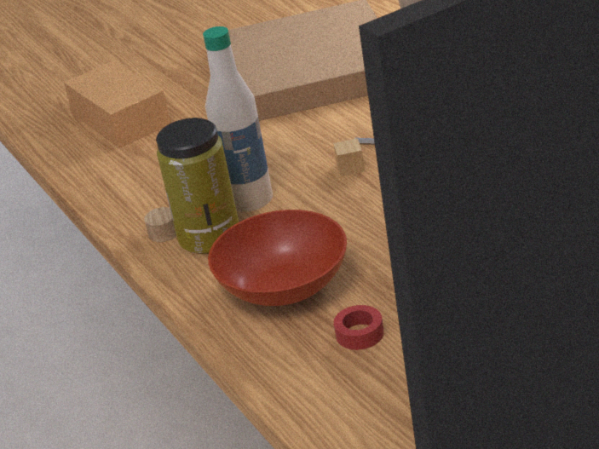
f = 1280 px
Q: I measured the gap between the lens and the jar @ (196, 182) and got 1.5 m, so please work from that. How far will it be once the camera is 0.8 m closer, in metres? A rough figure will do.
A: 0.7 m
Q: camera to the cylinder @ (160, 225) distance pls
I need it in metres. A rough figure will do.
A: 1.6 m
